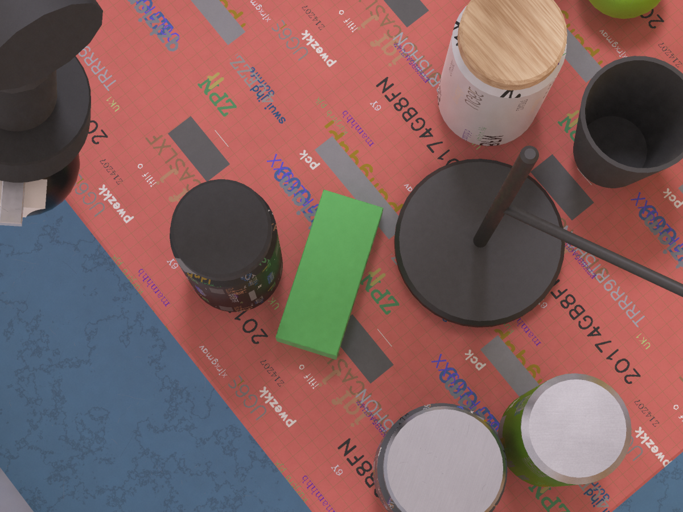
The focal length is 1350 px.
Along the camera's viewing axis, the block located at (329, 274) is 36 in out.
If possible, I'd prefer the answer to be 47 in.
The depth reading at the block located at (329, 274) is 36 in.
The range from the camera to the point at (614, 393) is 32 in.
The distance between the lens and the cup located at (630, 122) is 38 in.
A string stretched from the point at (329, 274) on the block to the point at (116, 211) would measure 6 in.
